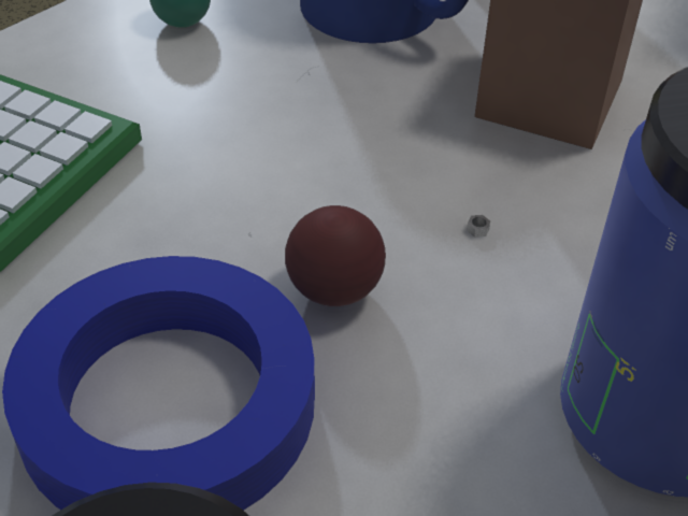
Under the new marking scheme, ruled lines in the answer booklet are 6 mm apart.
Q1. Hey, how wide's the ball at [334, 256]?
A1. 41 mm

